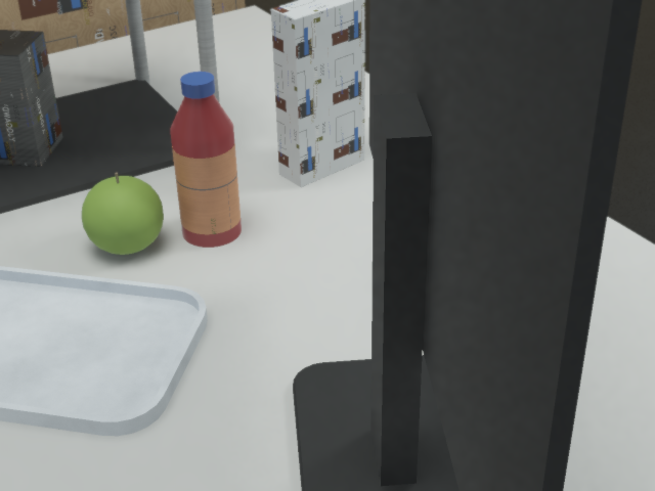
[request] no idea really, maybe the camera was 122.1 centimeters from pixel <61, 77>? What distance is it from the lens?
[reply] 130.3 centimeters
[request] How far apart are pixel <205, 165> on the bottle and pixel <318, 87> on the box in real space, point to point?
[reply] 16.4 centimeters
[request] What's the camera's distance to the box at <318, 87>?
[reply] 101.2 centimeters
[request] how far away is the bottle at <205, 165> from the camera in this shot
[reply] 91.7 centimeters
